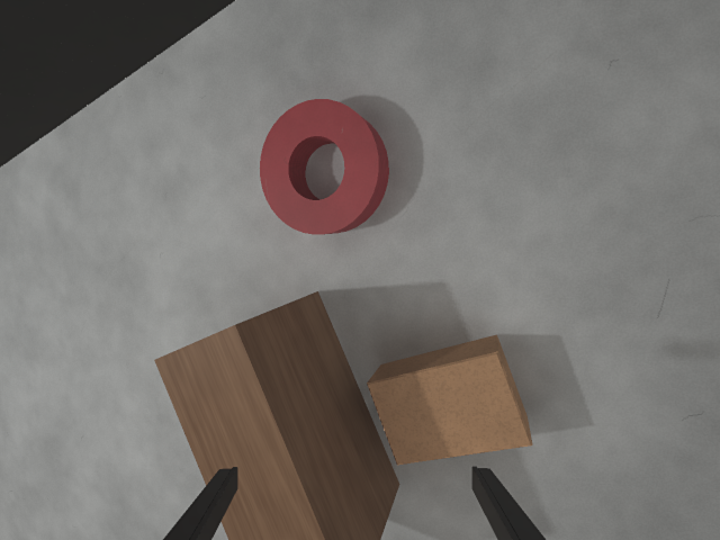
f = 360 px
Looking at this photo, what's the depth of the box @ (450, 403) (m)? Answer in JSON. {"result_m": 0.169}
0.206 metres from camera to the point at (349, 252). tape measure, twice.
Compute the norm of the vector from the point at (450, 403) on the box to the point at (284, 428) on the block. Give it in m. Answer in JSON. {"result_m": 0.076}
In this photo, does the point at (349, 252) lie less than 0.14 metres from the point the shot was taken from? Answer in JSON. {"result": false}
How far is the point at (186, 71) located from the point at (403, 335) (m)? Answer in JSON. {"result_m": 0.21}
